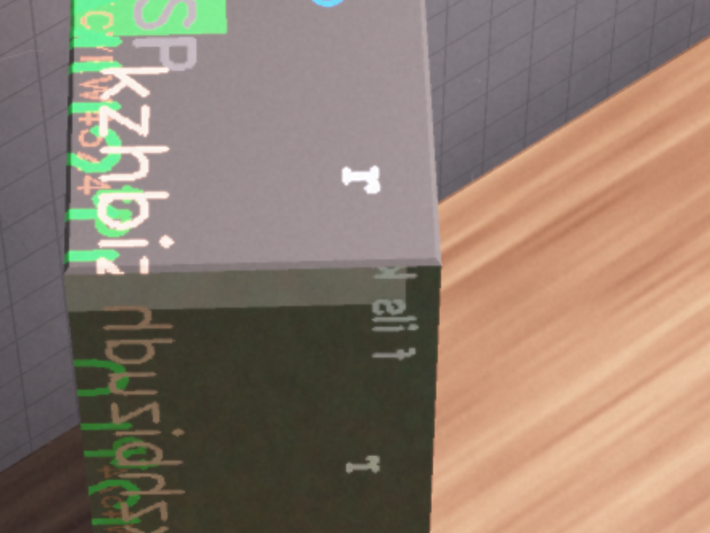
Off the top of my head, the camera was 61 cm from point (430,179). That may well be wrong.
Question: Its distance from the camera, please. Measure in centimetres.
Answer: The depth is 47.4 cm.

